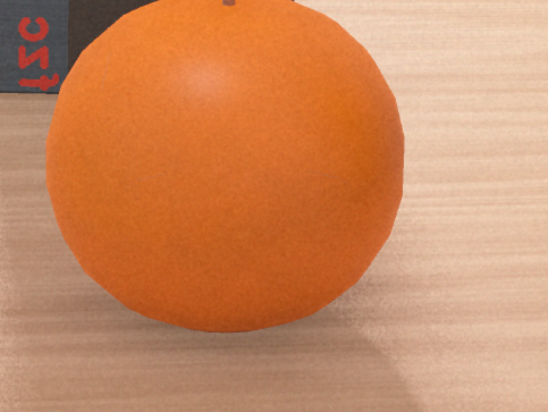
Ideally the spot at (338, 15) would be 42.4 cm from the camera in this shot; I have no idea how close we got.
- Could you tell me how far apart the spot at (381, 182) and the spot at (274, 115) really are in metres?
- The distance is about 0.028 m.
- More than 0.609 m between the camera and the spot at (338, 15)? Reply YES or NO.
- YES
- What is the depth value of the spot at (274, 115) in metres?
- The spot at (274, 115) sits about 0.695 m away.
